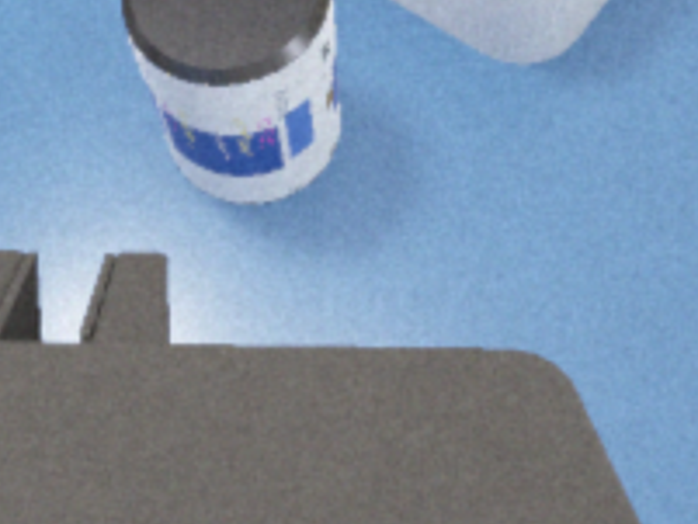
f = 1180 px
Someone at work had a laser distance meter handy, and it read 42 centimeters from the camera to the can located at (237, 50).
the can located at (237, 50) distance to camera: 42 centimeters.
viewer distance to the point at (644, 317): 50.6 centimeters.
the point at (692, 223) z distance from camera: 52 centimeters.
